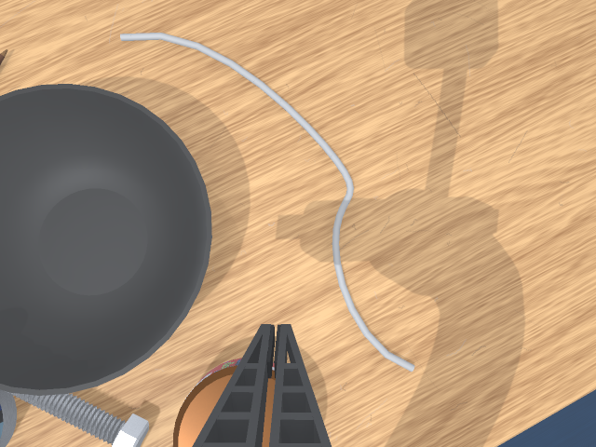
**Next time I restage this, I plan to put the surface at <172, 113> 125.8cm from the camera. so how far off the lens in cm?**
32.6 centimeters

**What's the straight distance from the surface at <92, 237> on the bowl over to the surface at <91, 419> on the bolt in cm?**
11.6 centimeters

